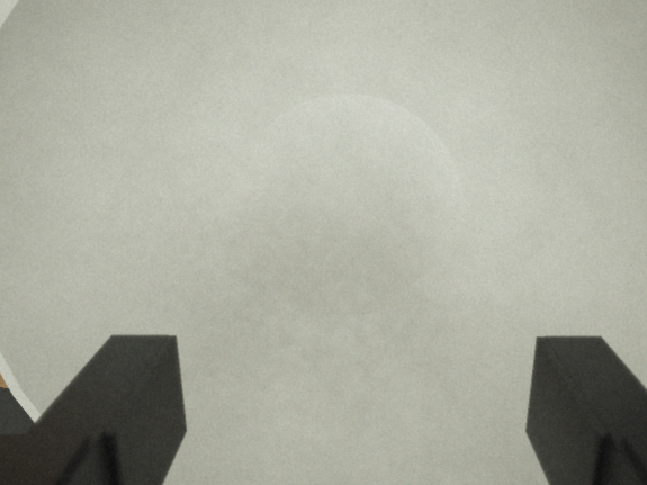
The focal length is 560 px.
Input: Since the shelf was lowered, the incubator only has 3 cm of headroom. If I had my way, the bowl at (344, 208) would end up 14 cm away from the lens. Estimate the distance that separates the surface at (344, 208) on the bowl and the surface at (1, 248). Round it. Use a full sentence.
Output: A straight line from the surface at (344, 208) on the bowl to the surface at (1, 248) would be 10 cm long.
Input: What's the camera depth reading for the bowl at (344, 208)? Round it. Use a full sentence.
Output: The camera sees the bowl at (344, 208) at a depth of 19 cm.
